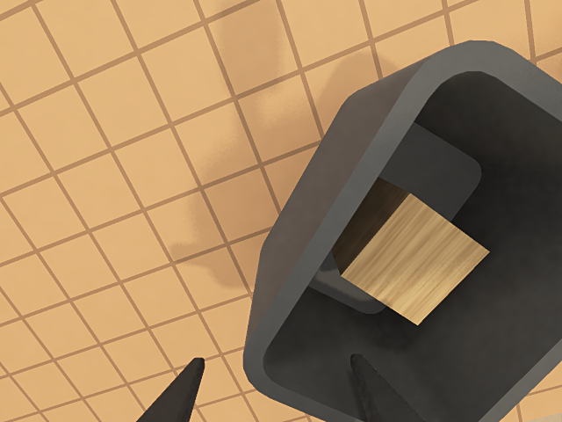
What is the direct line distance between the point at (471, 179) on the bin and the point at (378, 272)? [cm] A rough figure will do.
9 cm
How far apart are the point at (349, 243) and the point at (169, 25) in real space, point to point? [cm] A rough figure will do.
15 cm
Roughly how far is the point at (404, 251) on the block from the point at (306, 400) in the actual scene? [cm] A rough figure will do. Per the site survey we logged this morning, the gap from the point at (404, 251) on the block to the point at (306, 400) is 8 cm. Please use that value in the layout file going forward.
8 cm
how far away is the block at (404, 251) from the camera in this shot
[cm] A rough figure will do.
14 cm
